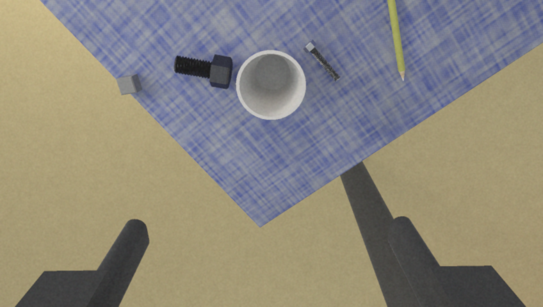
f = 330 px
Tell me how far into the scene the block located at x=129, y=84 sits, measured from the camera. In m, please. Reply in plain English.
Approximately 0.373 m.
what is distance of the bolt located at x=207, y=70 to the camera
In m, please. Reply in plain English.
0.36 m.
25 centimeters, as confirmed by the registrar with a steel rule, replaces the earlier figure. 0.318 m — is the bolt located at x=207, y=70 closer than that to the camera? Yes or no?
yes
